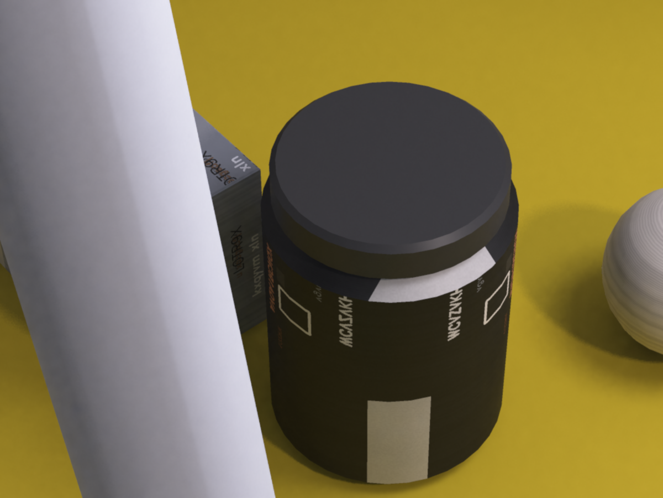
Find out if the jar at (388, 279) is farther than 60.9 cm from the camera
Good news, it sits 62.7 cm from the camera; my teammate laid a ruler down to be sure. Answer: yes
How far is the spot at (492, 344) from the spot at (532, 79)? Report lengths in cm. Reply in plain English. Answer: 21.9 cm
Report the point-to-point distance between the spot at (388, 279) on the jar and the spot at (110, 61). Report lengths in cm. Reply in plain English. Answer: 29.6 cm
